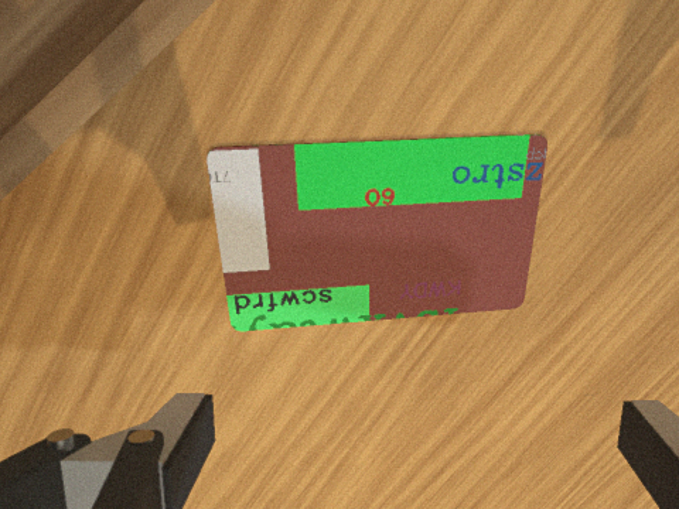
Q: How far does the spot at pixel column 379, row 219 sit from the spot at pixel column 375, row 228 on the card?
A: 0.3 cm.
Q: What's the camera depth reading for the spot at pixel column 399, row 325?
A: 17.2 cm.
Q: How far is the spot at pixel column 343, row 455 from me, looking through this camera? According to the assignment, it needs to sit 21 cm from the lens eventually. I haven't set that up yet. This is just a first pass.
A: 19.6 cm.
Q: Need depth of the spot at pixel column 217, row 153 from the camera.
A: 14.1 cm.
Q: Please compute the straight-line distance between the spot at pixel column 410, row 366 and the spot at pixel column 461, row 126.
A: 7.7 cm.
